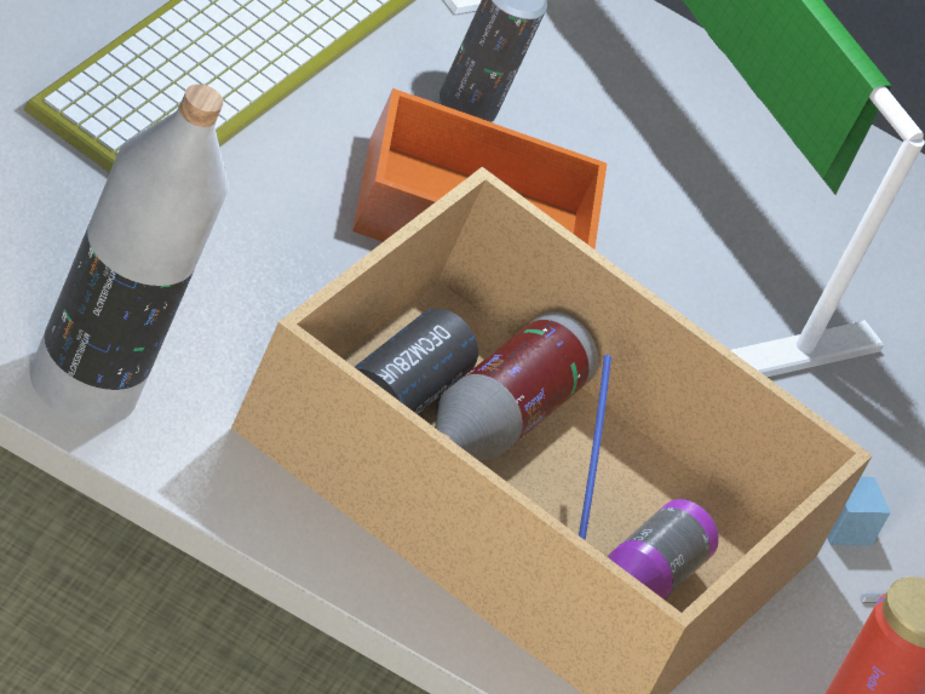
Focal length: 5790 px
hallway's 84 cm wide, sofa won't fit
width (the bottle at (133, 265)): 9 cm
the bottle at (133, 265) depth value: 439 cm
